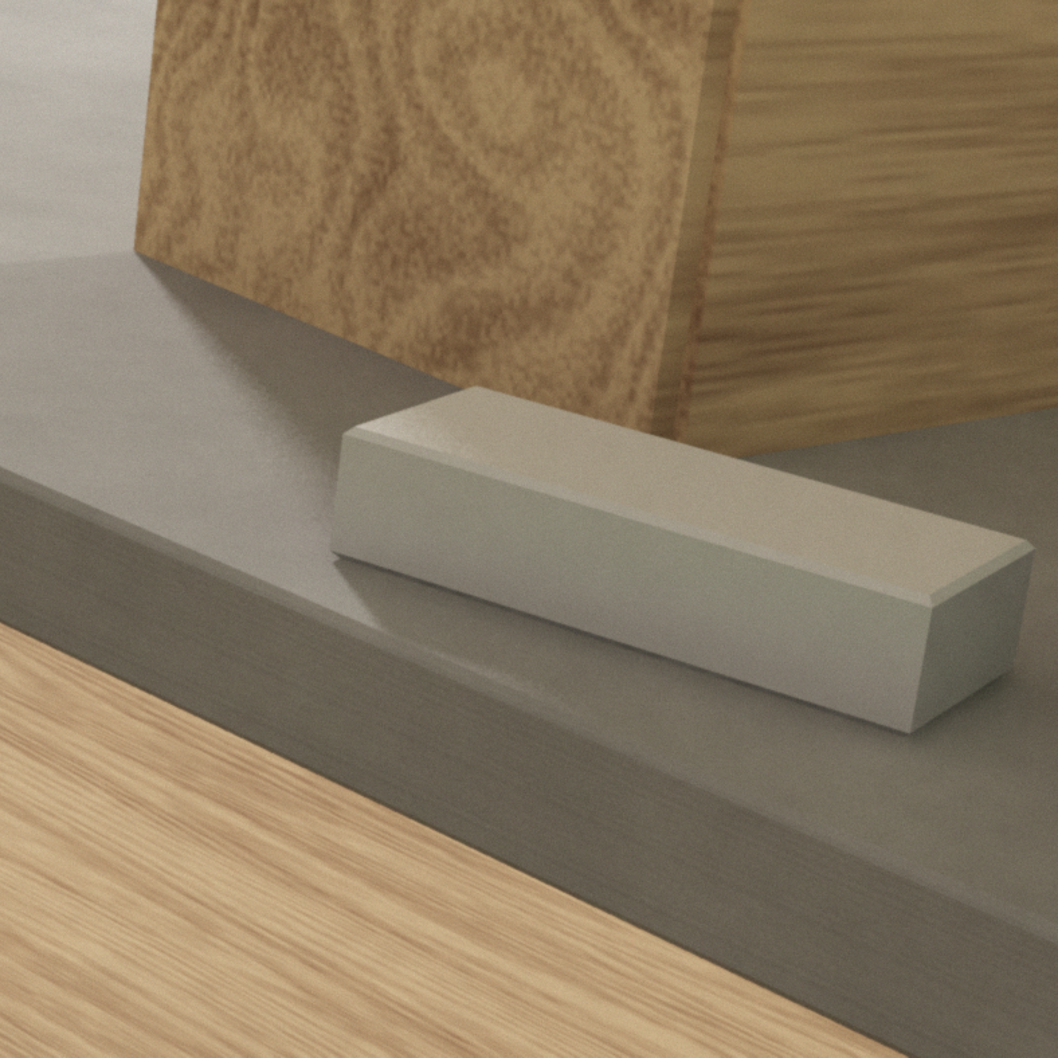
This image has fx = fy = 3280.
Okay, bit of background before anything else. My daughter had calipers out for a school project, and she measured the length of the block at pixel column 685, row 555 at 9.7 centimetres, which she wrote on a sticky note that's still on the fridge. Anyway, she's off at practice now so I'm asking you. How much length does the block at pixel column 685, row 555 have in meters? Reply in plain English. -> No need to estimate: it's 0.097 m.
